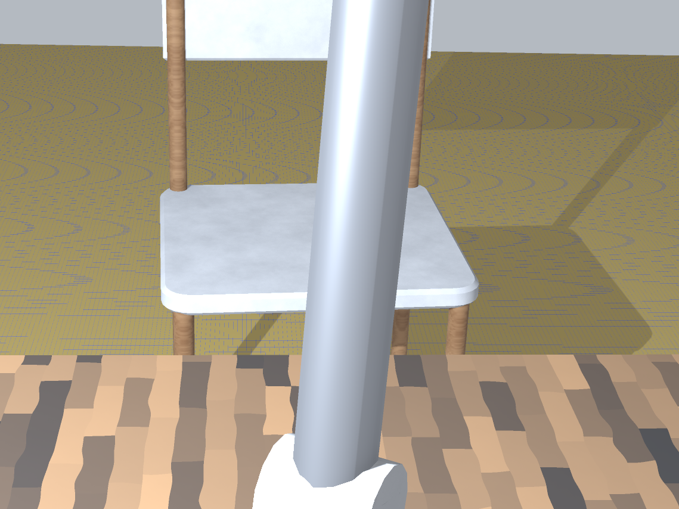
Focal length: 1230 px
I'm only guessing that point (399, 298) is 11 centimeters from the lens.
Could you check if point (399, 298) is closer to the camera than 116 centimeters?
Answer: no
